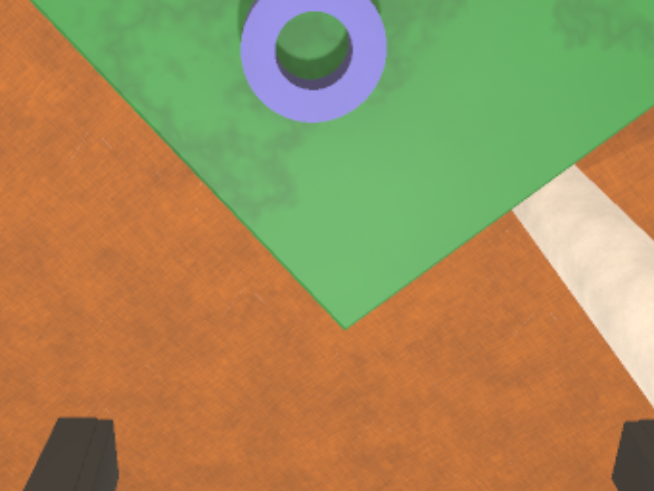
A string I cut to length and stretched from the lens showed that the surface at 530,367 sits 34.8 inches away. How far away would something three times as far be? 104.4 inches.
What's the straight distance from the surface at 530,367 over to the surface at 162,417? 15.8 inches.
